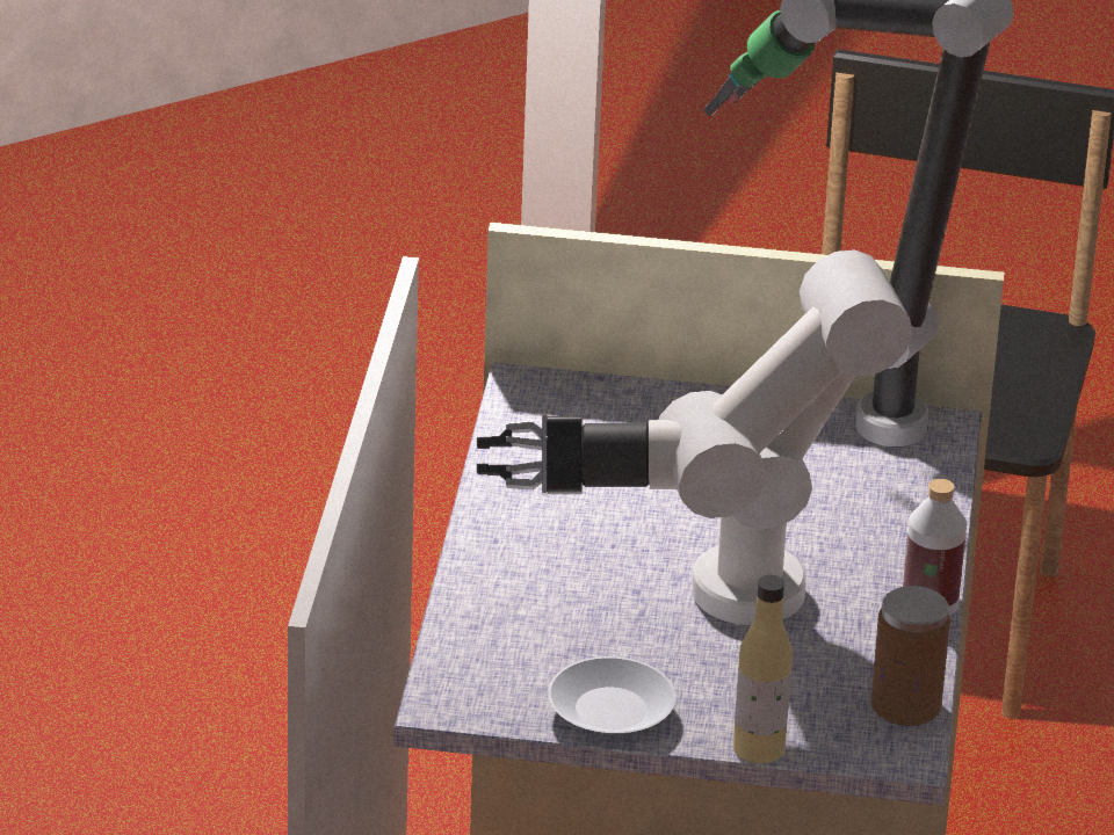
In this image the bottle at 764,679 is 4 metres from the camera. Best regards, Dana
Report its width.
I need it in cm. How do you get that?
Distance ≈ 400.0 cm (given)
Opposite edges: (738, 667), (790, 671)
Size in pixels = √((790 − 738)² + (671 − 667)²) = 52 px
Focal length ≈ 4500 px
True size = distance × size in pixels ÷ focal length = 400.0 × 52 ÷ 4500 = 4.6 cm
